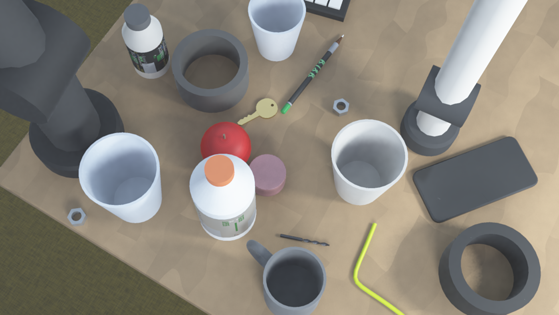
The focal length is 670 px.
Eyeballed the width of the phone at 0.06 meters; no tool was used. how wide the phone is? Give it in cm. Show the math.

Distance from the camera ≈ 82.7 cm
Opposite edges: (464, 152), (485, 205)
Apparent size = √((485 − 464)² + (205 − 152)²) = 57 px
Actual size = distance from the camera × apparent size / focal length = 82.7 × 57 / 670 = 7.0 cm
